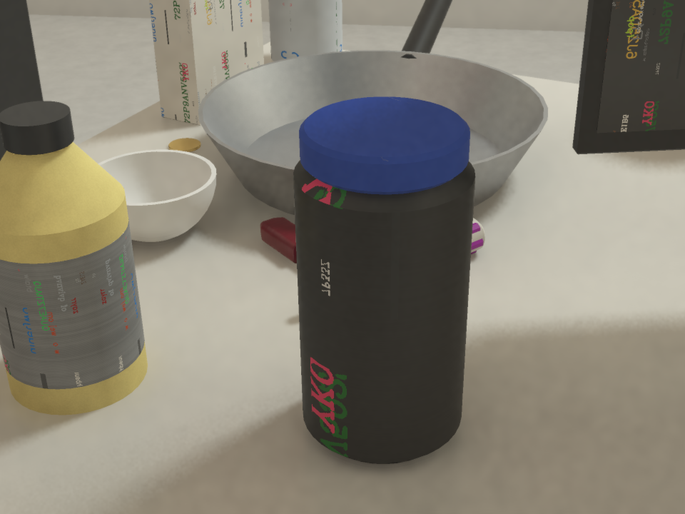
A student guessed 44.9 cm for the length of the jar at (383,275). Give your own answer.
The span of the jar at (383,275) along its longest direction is 15.4 cm.
